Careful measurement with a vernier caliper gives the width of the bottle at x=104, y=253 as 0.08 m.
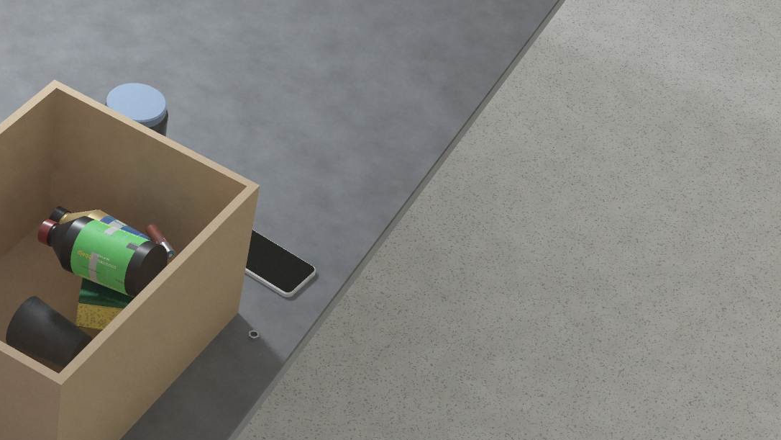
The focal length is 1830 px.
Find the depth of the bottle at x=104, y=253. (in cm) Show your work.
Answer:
True size ≈ 8.0 cm, as given
Endpoints: (90, 279), (111, 225)
Apparent size = √((111 − 90)² + (279 − 225)²) = 58 px
Distance from the camera = focal length × true size / apparent size = 1830 × 8.0 / 58 = 252.4 cm
